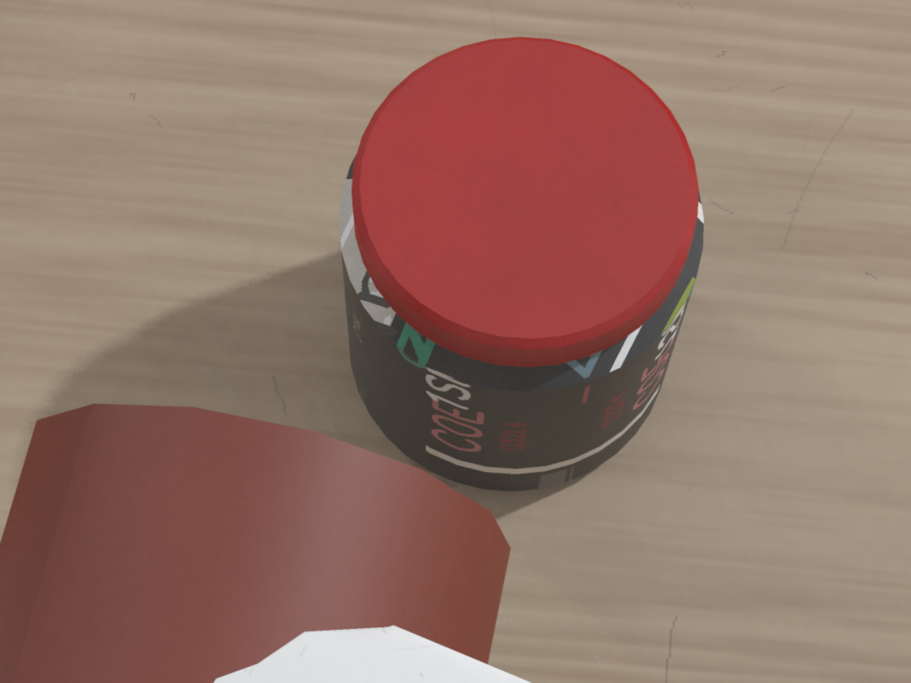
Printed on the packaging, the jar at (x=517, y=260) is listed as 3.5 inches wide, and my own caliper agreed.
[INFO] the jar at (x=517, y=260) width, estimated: 3.5 inches.
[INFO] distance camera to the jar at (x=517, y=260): 18.8 inches.
